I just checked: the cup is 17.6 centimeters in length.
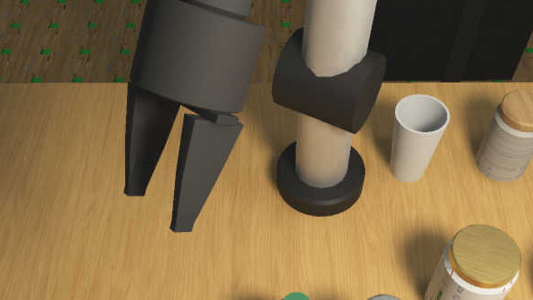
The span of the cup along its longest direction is 17.6 centimeters.
